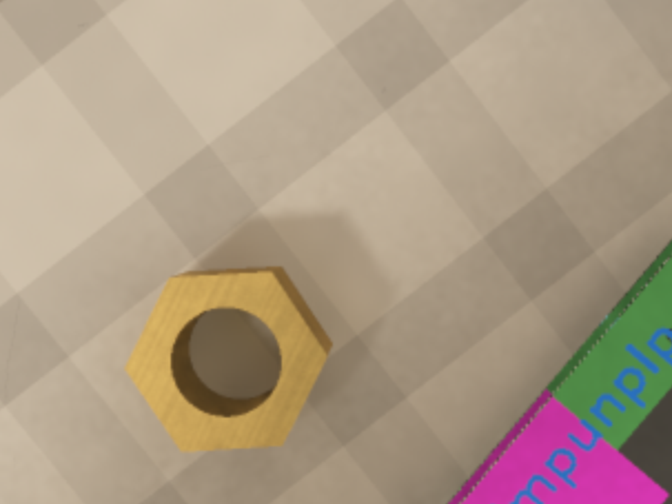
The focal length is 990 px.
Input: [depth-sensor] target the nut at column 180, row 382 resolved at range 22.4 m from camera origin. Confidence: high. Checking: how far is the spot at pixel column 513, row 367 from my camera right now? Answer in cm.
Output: 23.6 centimeters
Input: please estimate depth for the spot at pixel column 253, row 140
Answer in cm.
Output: 23.7 centimeters
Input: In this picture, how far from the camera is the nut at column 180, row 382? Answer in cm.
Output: About 22.4 centimeters, going by the photo. Is 22.4 m a typo?
